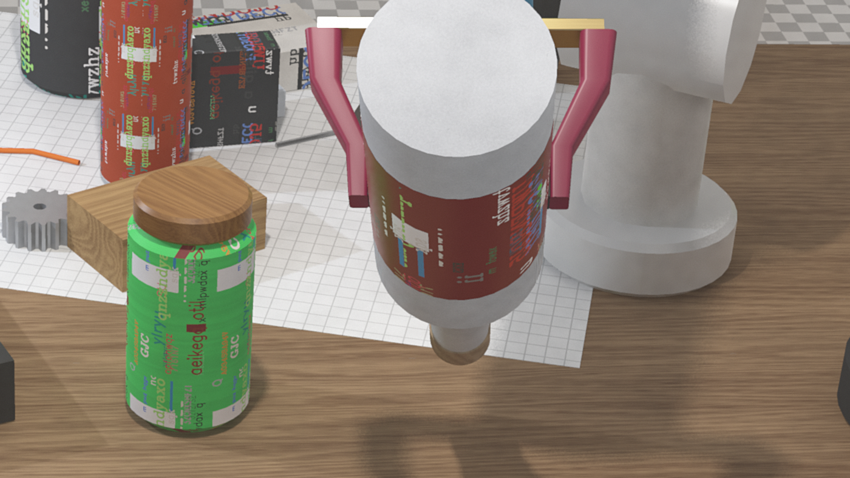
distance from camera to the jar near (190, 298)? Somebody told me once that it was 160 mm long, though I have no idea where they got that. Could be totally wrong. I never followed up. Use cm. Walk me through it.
Actual size ≈ 13.5 cm
Edge pixels: (188, 432), (192, 166)
Size in pixels = √((192 - 188)² + (432 - 166)²) = 266 px
Focal length ≈ 2390 px
Depth = focal length · actual size / size in pixels = 2390 · 13.5 / 266 = 121.3 cm
